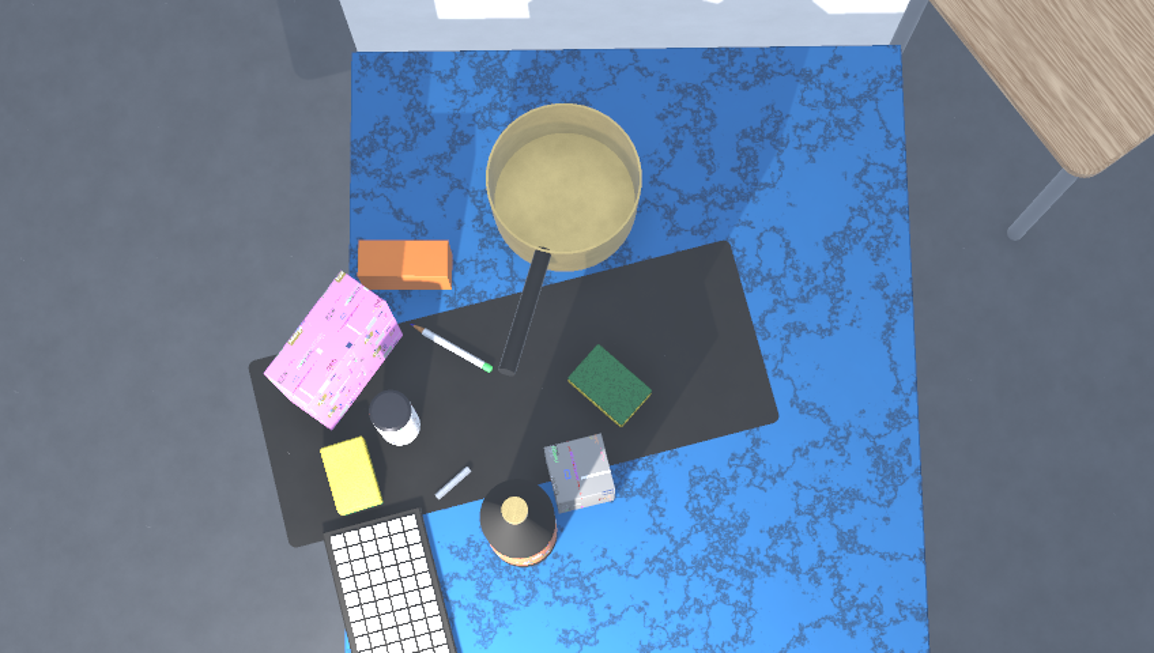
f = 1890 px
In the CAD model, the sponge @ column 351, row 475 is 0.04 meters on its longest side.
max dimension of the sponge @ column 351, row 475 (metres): 0.04
